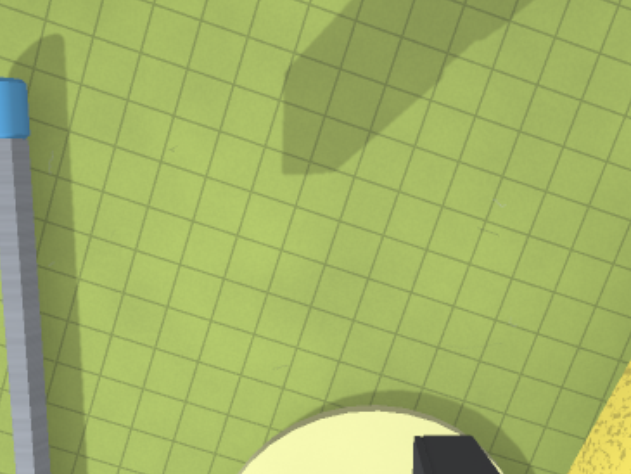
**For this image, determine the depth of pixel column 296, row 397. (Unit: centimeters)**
Pixel column 296, row 397 sits about 16.3 cm away.

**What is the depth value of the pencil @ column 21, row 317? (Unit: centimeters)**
Maybe 15.2 cm.

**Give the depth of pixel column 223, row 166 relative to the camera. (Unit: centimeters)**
The camera is 15.5 cm from pixel column 223, row 166.

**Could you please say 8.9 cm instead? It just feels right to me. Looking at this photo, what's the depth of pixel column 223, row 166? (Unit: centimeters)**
Maybe 15.5 cm.

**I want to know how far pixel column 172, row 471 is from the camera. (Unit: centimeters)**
Approximately 16.7 cm.

